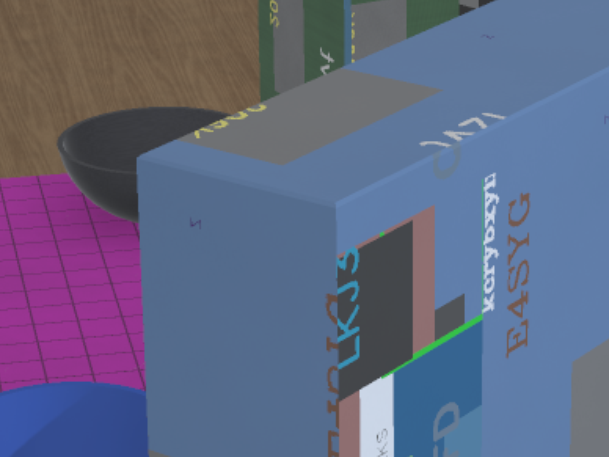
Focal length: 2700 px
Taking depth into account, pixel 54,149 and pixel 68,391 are 3.29m apart.
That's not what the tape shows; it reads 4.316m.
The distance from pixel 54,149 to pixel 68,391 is 4.316m.
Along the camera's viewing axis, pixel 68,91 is 5.93m out.
